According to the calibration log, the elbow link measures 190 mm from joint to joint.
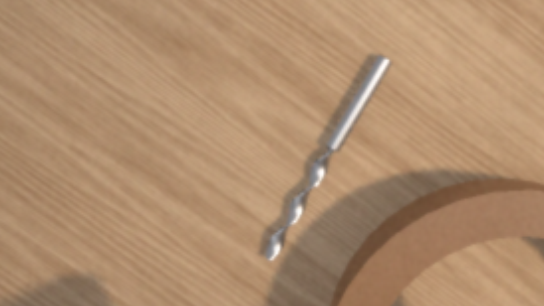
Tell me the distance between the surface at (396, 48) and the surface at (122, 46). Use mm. Straight line: 74 mm.
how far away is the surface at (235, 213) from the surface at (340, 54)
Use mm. It comes to 53 mm.
